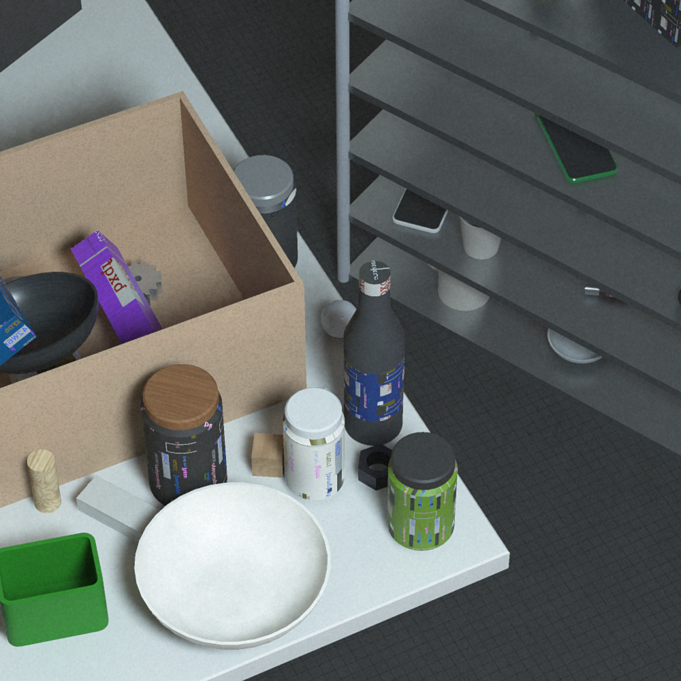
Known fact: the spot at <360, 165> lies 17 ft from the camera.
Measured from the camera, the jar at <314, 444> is 9.9 ft away.
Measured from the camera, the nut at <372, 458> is 10.3 ft away.
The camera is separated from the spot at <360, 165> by 17 ft.
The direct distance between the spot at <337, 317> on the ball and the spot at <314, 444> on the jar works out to 1 ft.
